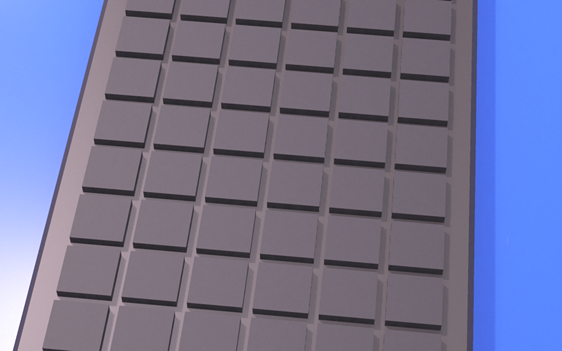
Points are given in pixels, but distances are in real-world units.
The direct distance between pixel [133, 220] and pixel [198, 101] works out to 49 mm.
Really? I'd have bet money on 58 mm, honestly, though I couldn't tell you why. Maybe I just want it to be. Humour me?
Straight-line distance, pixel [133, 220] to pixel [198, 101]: 49 mm.
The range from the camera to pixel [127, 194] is 398 mm.
